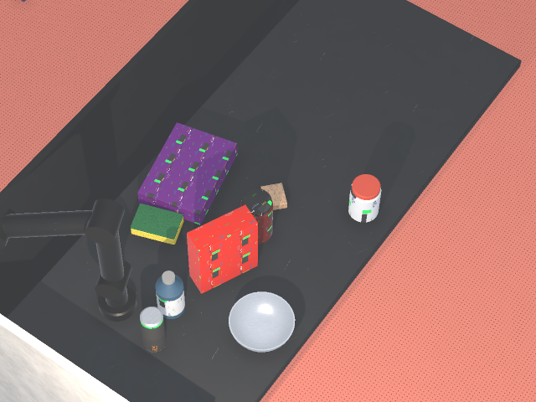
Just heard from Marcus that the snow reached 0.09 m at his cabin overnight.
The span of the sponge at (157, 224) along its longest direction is 0.12 m.
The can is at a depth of 3.09 m.
